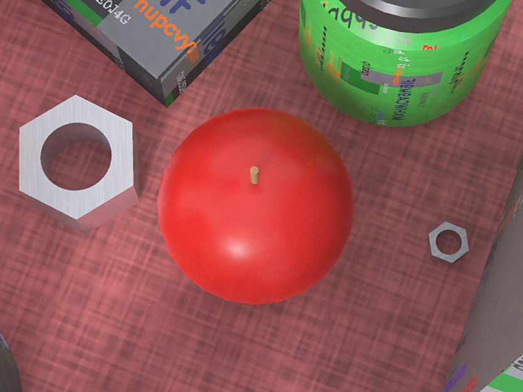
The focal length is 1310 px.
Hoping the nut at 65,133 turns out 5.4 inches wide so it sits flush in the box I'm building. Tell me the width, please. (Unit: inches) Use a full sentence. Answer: The physical width of the nut at 65,133 comes out to 1.7 inches.
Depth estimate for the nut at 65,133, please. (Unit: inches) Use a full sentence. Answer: Seen from the camera, the nut at 65,133 lies at a depth of 17.9 inches.
